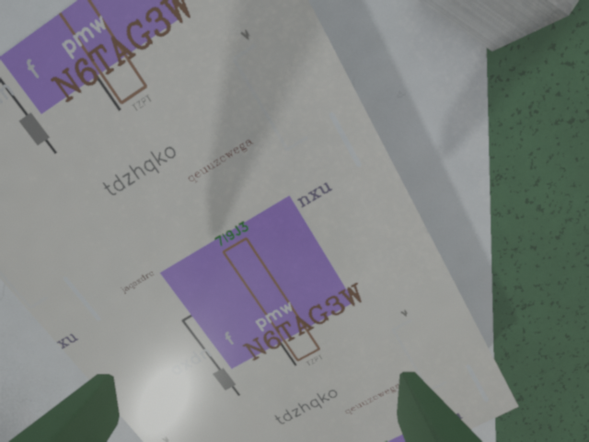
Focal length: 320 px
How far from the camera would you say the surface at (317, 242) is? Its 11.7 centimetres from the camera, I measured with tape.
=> 11.7 centimetres
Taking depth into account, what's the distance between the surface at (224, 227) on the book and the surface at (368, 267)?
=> 5.5 centimetres
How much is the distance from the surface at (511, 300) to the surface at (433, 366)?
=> 5.8 centimetres
